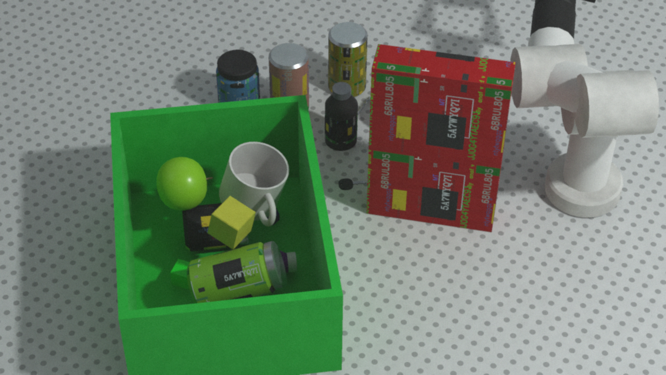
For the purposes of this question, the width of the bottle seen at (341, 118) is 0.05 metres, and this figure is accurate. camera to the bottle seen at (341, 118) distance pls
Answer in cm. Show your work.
Real span = 5.0 cm, as given
Edge pixels: (324, 116), (357, 116)
Span in the image = 357 − 324 = 33 px
Focal length ≈ 1350 px
Depth = focal length × real span / span in the image = 1350 × 5.0 / 33 = 204.5 cm
